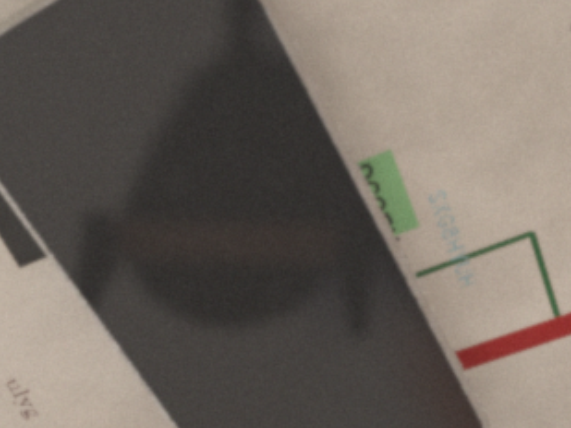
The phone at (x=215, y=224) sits 147 mm from the camera.
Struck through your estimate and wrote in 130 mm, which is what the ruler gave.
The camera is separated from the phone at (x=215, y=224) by 130 mm.
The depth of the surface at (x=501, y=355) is 154 mm.
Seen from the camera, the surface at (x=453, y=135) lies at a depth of 134 mm.
